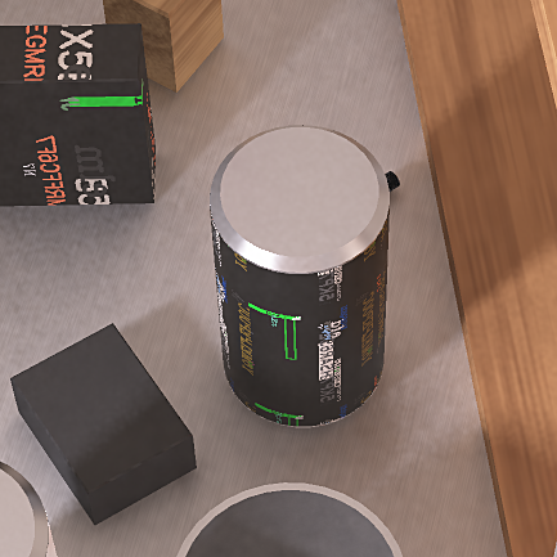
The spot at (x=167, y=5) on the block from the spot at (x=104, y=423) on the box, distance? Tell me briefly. roughly 192 millimeters
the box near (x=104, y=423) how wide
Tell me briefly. 50 millimeters or so.
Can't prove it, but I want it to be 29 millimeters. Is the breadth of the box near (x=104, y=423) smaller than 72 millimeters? yes
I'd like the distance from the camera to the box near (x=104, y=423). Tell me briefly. About 856 millimeters from the camera.
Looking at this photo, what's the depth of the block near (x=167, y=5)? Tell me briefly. 931 millimeters.
